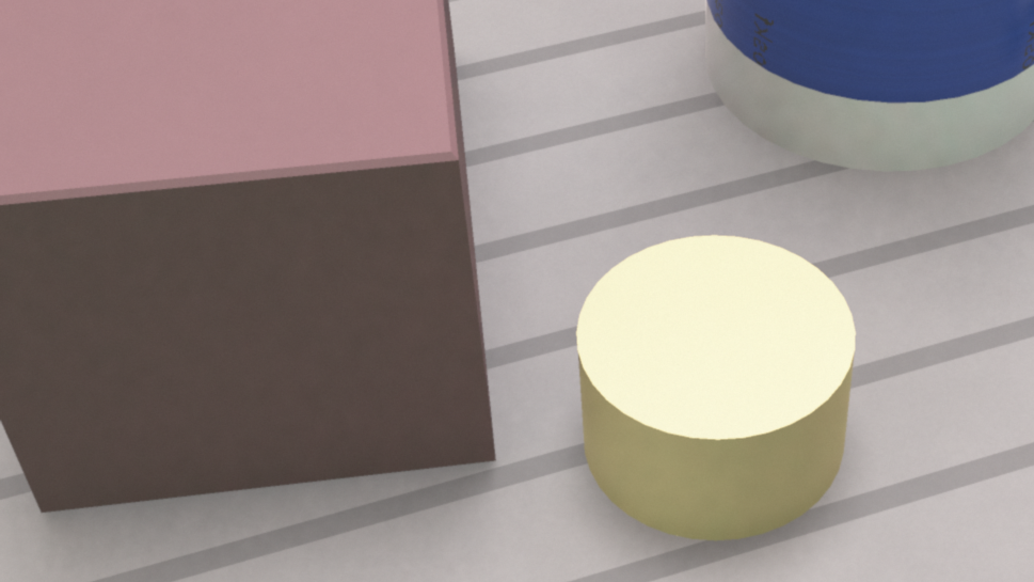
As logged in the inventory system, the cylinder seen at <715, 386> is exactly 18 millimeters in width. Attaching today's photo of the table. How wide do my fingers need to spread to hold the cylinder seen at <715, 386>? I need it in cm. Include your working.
Physical size ≈ 1.8 cm (from the question)
Answer: 1.8 cm
